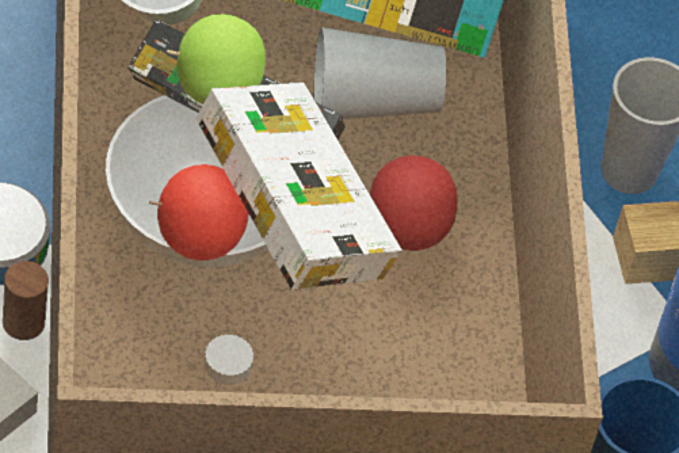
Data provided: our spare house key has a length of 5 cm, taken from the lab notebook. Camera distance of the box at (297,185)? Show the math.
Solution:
Actual span ≈ 18.5 cm
Endpoints: (241, 87), (352, 281)
Span in pixels = √((352 − 241)² + (281 − 87)²) = 224 px
Focal length ≈ 3290 px
Depth = focal length × actual span / span in pixels = 3290 × 18.5 / 224 = 271.7 cm
